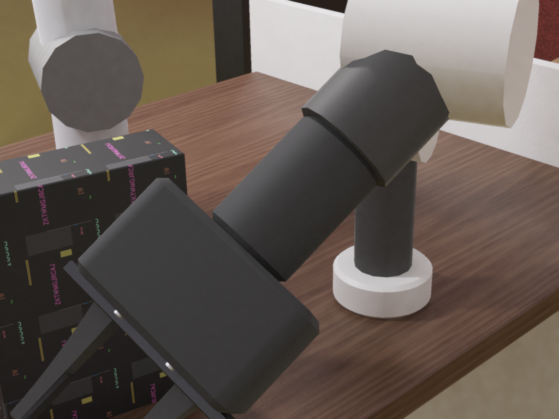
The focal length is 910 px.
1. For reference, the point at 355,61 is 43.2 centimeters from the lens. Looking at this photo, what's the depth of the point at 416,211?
105.9 centimeters.
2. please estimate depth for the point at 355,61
43.2 centimeters.
